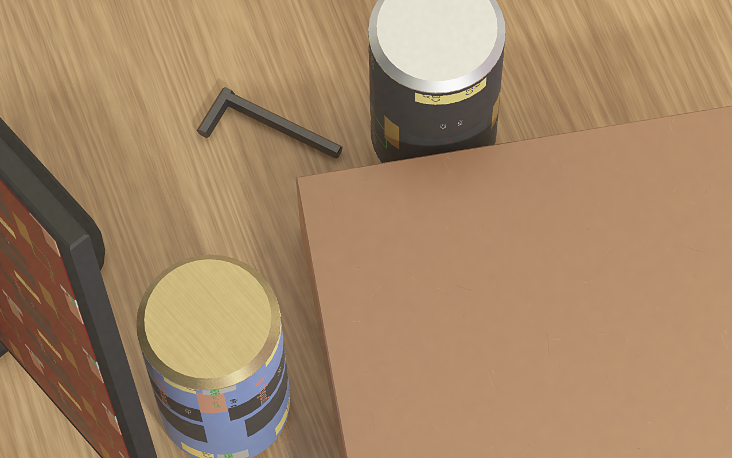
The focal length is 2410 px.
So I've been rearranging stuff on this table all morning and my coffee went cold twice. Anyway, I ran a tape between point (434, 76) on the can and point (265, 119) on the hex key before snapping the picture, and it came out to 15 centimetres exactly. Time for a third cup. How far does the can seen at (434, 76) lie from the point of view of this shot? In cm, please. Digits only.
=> 116.2
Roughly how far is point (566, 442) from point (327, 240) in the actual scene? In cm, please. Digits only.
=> 15.5
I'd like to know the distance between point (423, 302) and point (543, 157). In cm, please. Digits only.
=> 9.8
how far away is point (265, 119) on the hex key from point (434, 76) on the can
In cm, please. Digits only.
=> 15
